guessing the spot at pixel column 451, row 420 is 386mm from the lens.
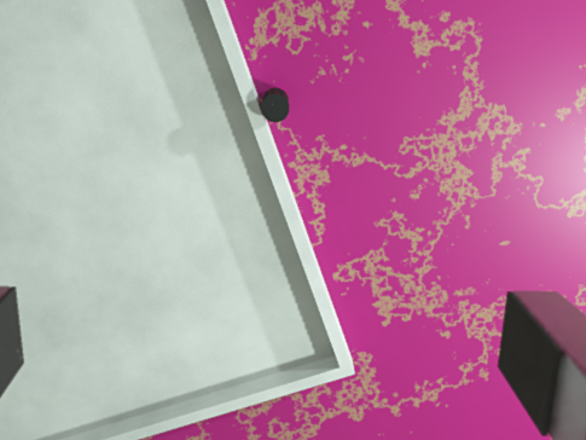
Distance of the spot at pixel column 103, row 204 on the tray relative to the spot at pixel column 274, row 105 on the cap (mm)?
Estimated: 133mm.

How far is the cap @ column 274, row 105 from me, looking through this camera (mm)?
385mm or so.

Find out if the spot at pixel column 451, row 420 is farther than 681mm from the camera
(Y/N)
N

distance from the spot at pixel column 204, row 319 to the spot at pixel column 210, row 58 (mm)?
Around 175mm.

